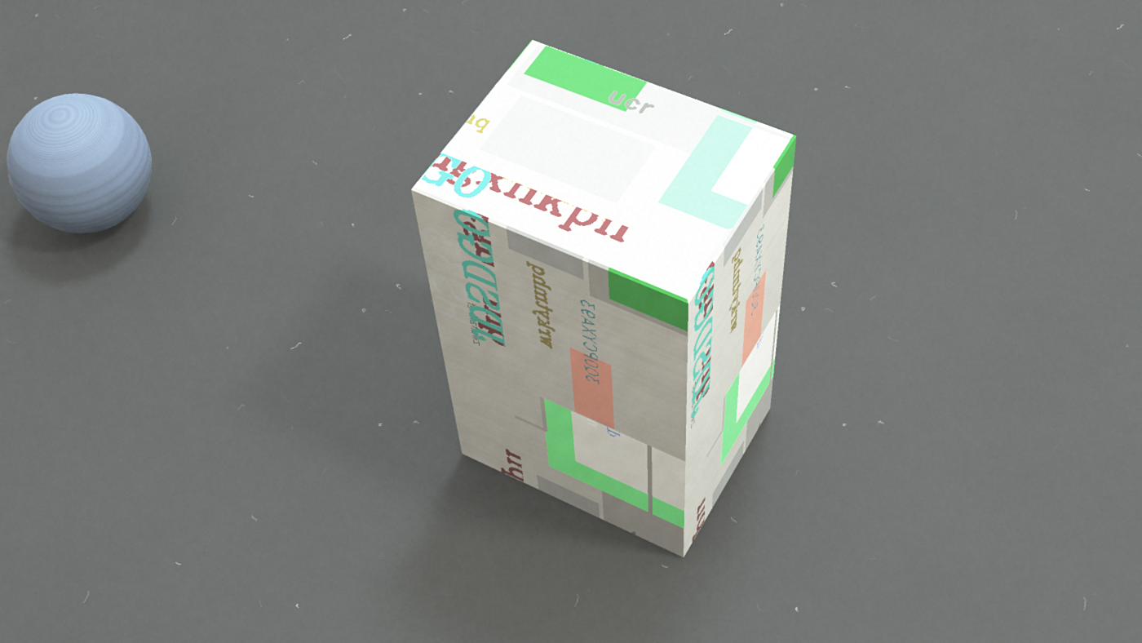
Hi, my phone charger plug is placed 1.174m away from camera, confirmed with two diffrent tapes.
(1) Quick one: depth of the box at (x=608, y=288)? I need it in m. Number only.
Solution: 0.458
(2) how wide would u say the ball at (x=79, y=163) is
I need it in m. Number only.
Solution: 0.055
